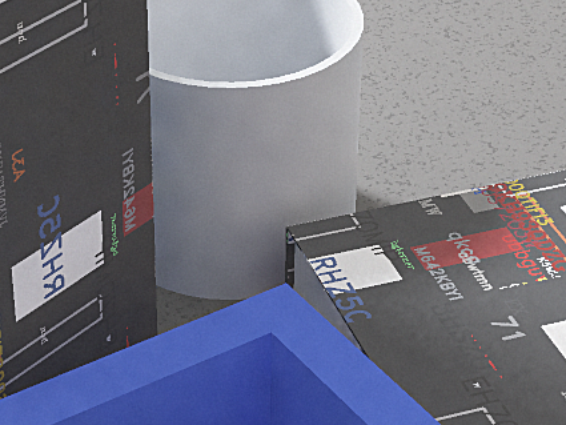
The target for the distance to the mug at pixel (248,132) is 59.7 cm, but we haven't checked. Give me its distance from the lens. 52.1 cm
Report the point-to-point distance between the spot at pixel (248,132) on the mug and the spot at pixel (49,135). 12 cm
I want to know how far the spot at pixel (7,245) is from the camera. 41.3 cm
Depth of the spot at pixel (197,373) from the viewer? 41.9 cm
